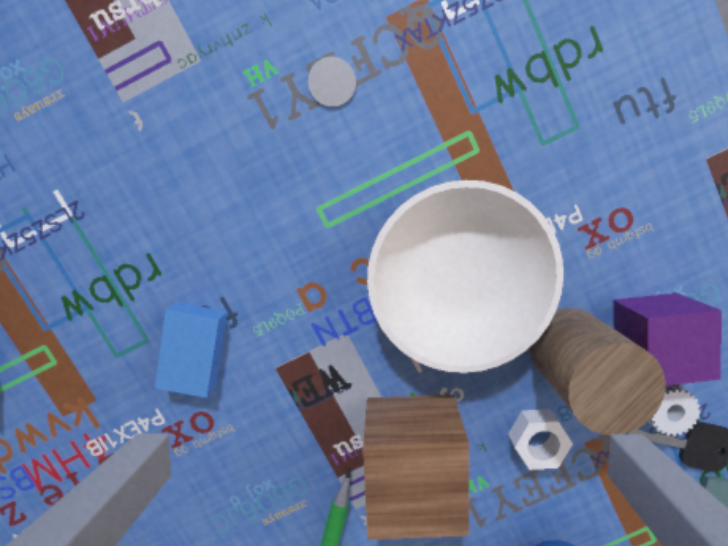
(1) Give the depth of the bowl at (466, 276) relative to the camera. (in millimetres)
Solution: 234 mm
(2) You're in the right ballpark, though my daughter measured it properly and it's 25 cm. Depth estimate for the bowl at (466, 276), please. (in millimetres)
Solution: 250 mm
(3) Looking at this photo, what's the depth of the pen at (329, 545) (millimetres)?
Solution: 278 mm
